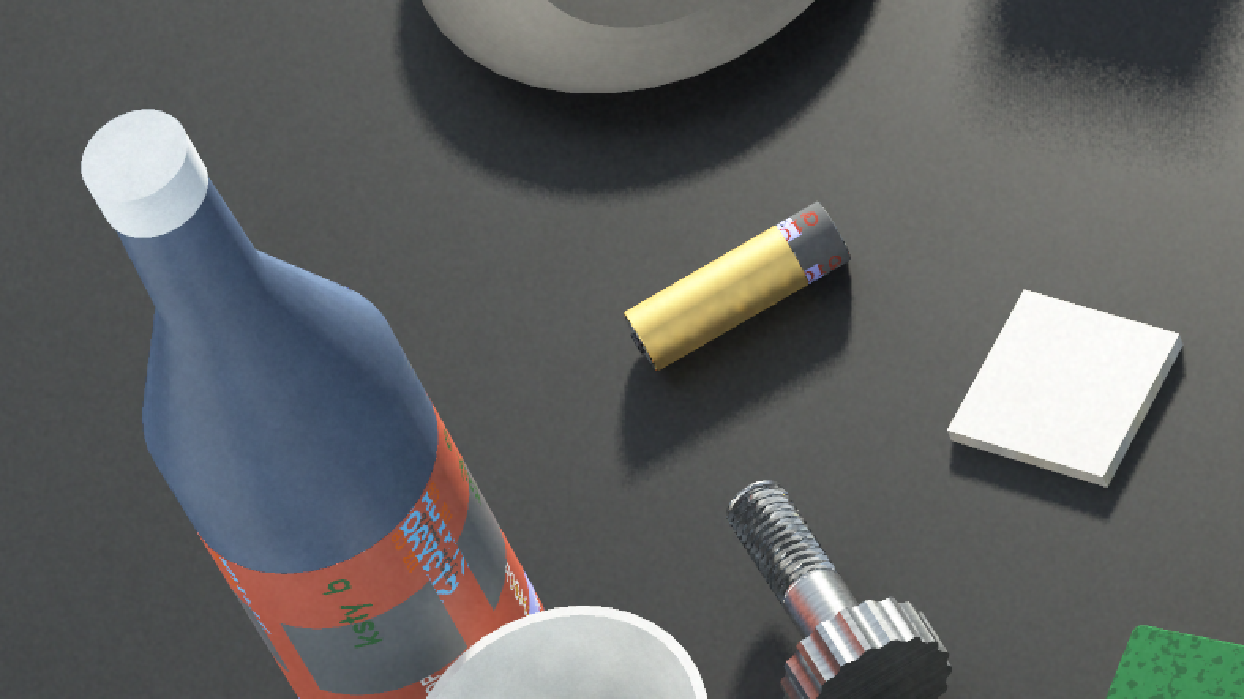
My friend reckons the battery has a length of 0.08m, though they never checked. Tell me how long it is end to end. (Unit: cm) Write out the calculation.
Depth: about 205.7 cm
Endpoints: (637, 344), (836, 228)
Span in the image = sqrt((836 - 637)^2 + (344 - 228)^2) = 230 px
Focal length: about 6670 px
Physical span = depth * span in the image / focal length = 205.7 * 230 / 6670 = 7.1 cm
